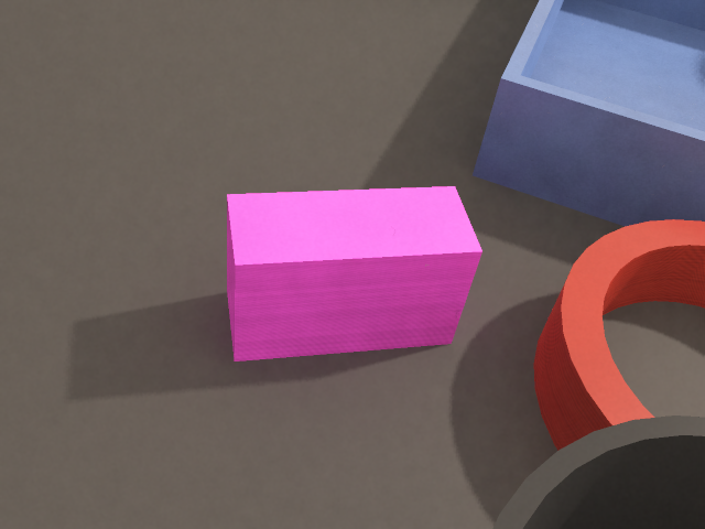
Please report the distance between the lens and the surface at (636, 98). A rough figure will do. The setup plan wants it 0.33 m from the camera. It's roughly 0.31 m from the lens.
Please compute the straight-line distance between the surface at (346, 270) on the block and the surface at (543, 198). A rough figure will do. Looks like 0.11 m.
